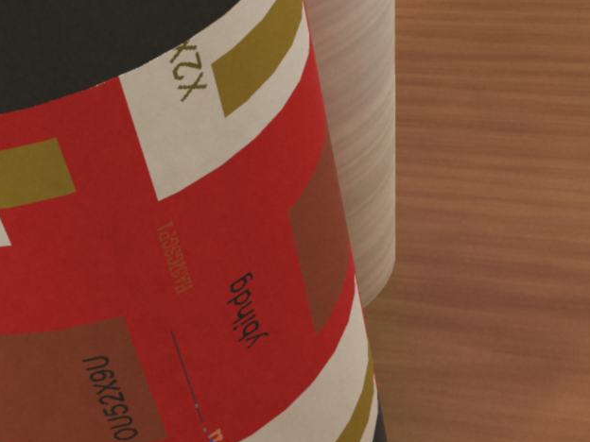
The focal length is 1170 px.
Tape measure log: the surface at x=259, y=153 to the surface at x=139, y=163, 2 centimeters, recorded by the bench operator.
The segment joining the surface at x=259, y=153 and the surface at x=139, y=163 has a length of 2 centimeters.
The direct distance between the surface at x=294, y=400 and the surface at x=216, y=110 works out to 6 centimeters.
